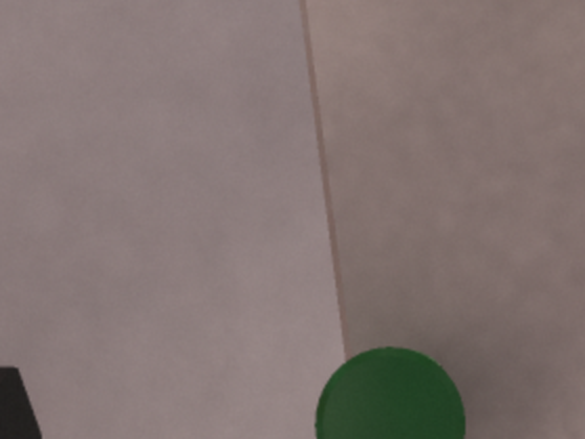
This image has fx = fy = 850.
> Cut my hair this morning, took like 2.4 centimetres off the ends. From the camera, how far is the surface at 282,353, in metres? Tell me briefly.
About 1.094 meters from the camera.
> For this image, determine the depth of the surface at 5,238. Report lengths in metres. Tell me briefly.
Its depth is about 1.177 meters.
